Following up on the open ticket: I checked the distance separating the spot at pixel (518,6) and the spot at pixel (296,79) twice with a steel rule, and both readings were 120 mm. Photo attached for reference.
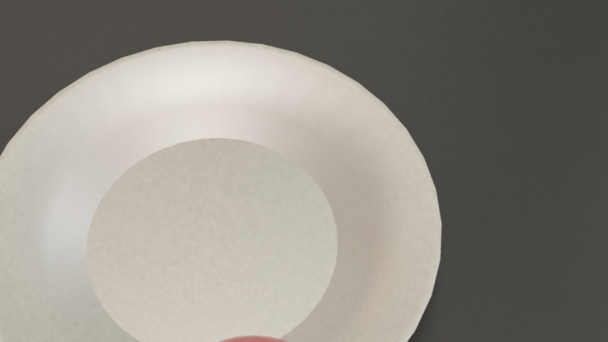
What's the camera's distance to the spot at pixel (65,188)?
348 mm

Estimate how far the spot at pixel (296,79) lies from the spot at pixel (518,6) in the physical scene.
120 mm

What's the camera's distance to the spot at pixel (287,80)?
371 mm

